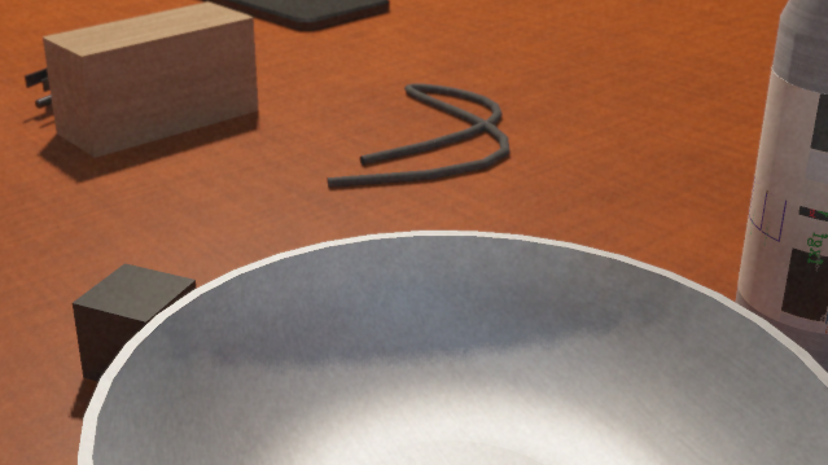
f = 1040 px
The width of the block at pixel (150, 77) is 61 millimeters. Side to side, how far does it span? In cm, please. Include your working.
Actual size ≈ 6.1 cm (as stated)
There's nothing to calculate: the width is 6.1 cm.
